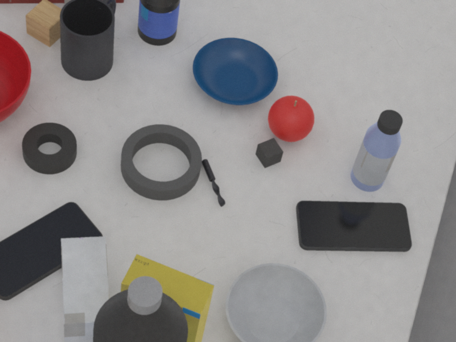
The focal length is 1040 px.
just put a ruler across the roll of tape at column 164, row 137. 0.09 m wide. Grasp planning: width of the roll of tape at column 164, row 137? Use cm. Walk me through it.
True size ≈ 9.0 cm (given)
There's nothing to calculate: the width is 9.0 cm.
